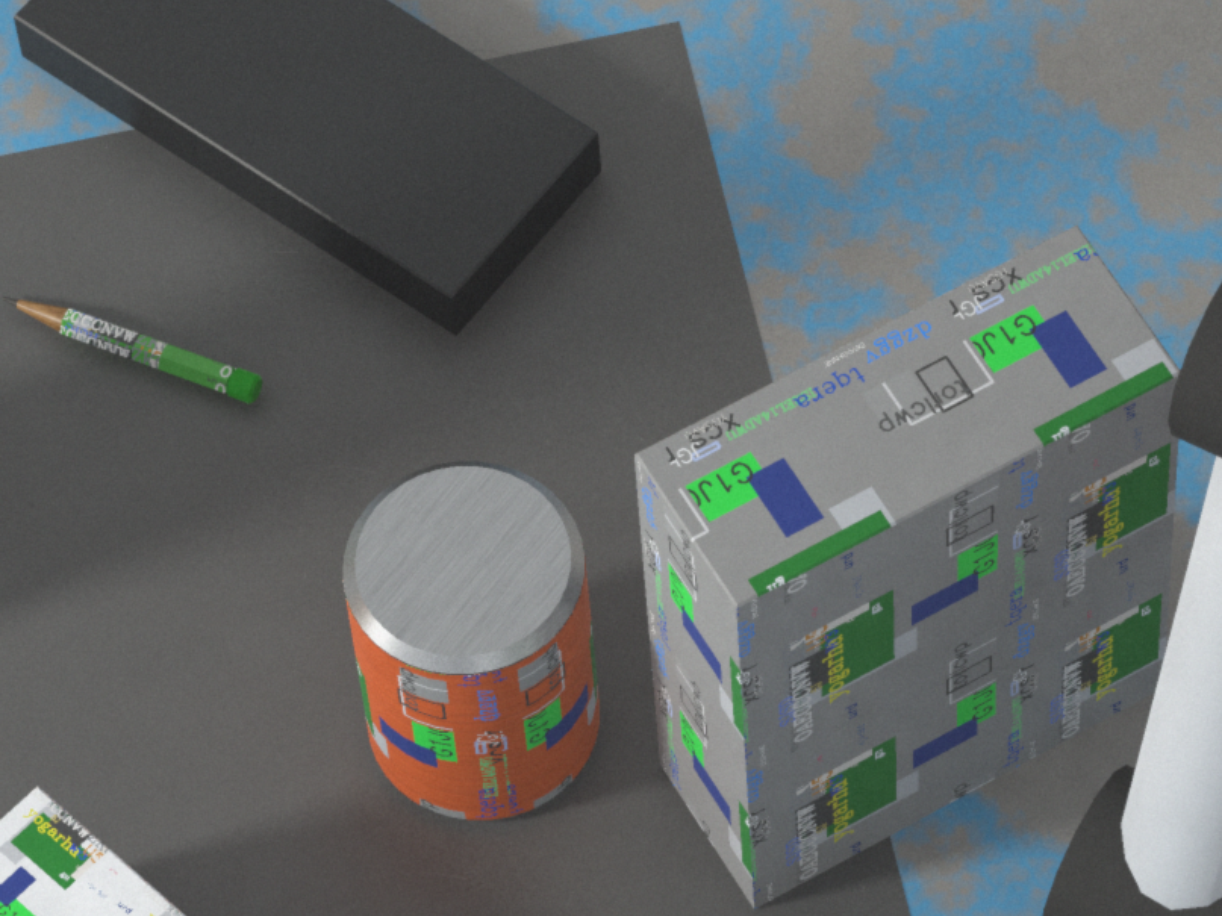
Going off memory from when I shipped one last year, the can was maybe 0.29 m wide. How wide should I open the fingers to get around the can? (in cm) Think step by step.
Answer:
Distance ≈ 208.9 cm
Opposite edges: (356, 659), (591, 623)
Span in pixels = √((591 - 356)² + (659 - 623)²) = 238 px
Focal length ≈ 6810 px
Real span = distance × span in pixels / focal length = 208.9 × 238 / 6810 = 7.3 cm
